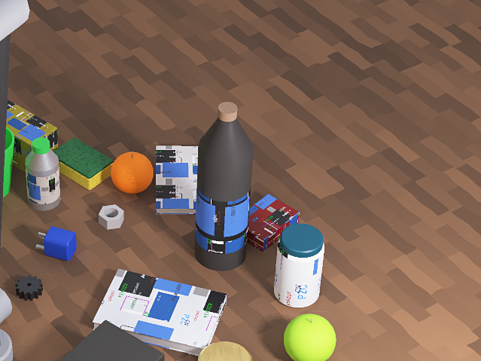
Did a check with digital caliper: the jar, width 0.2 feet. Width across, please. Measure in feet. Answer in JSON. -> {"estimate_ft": 0.2}
